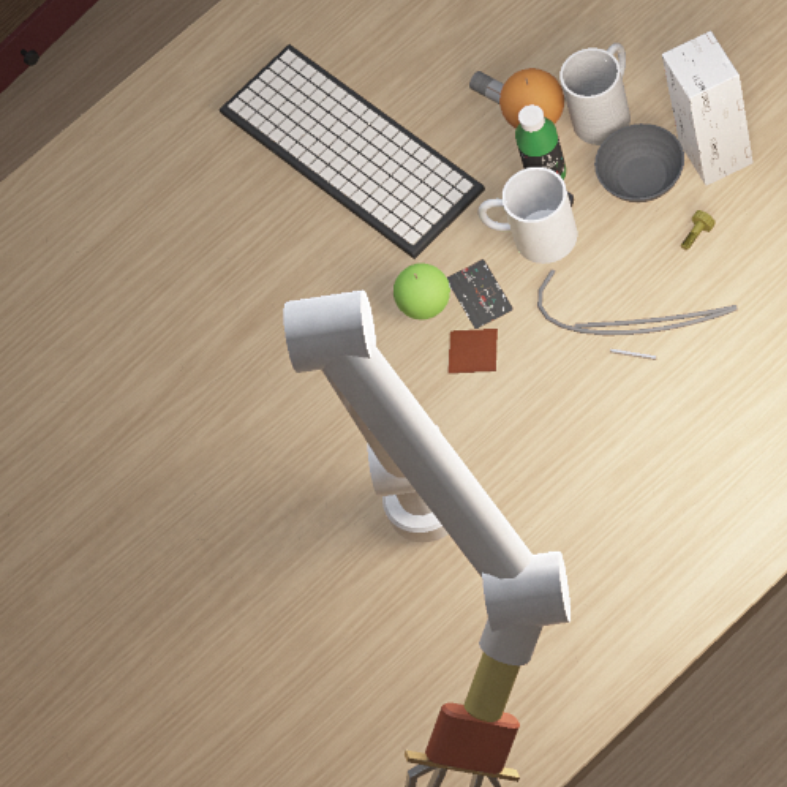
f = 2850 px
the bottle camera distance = 3.5 m
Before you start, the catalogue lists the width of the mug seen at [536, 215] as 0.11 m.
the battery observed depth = 3.54 m
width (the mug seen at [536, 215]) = 0.11 m
